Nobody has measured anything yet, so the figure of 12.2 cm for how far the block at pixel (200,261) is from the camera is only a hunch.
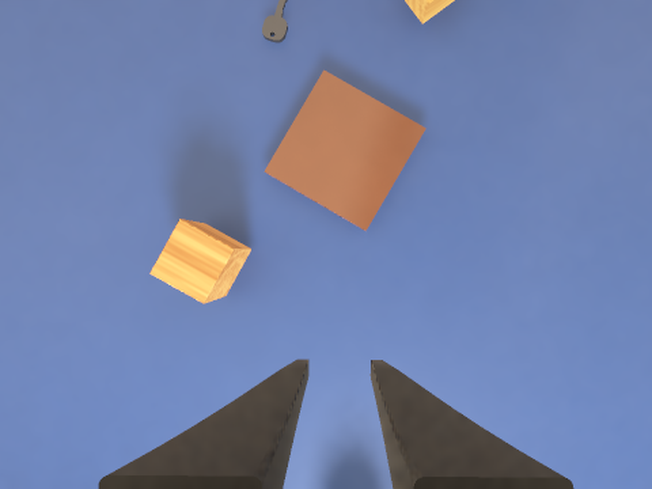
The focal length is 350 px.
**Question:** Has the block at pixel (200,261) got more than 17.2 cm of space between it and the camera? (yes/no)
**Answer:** Yes.

